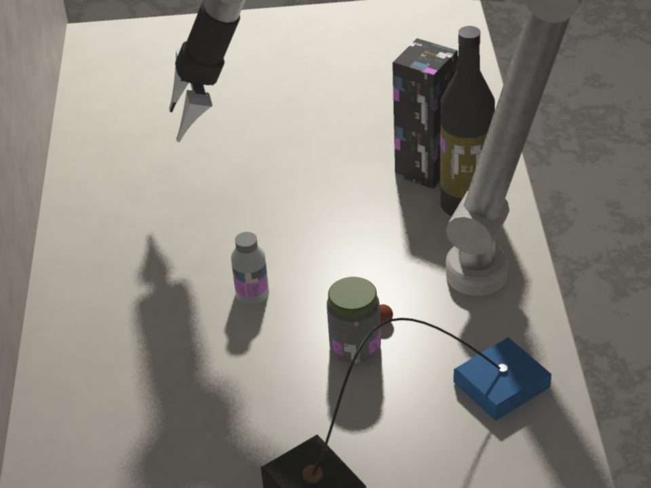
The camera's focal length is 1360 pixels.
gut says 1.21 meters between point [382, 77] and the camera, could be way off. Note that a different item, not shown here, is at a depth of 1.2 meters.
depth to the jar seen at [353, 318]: 1.74 meters.
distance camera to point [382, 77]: 2.28 meters.
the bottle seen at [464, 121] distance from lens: 1.88 meters.
